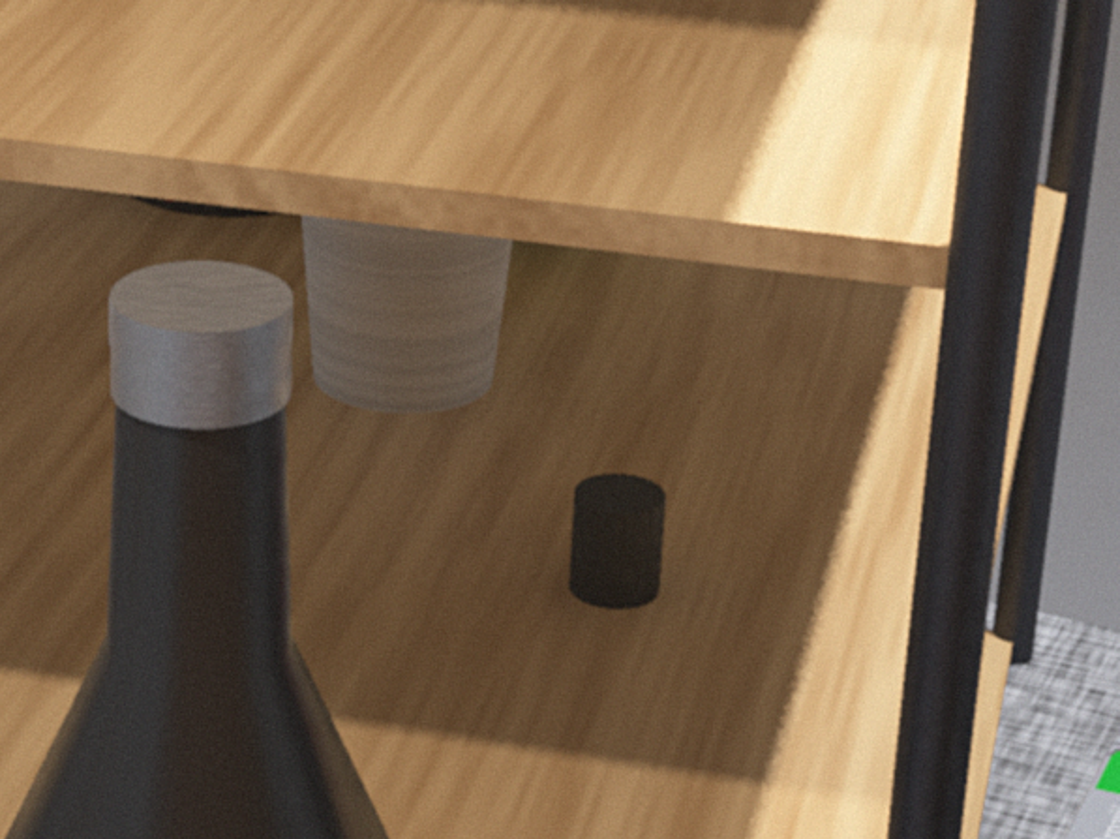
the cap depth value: 77.9 centimetres
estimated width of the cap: 2 centimetres
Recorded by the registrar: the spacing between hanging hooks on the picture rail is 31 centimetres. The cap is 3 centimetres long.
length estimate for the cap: 3 centimetres
